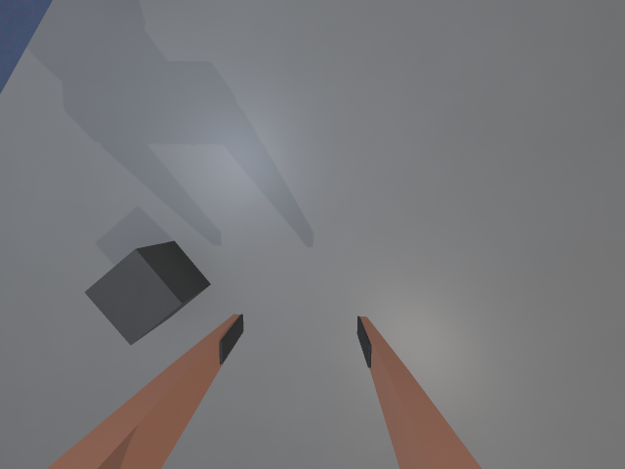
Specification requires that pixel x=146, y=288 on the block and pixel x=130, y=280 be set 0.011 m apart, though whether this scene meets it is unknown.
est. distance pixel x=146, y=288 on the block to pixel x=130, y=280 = 0.012 m.
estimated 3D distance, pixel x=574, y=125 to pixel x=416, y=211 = 0.137 m.
